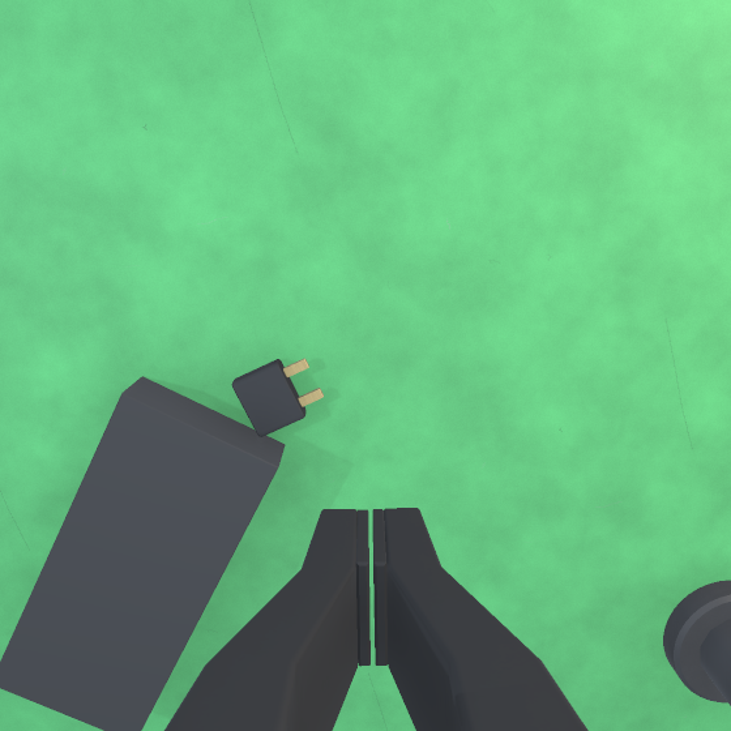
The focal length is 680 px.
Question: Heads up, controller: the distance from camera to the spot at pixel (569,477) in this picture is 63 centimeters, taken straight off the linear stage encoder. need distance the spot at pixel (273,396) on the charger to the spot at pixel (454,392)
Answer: 16.1 centimeters

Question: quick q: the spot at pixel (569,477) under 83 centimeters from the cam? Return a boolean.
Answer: True

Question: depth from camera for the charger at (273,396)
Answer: 58.5 centimeters

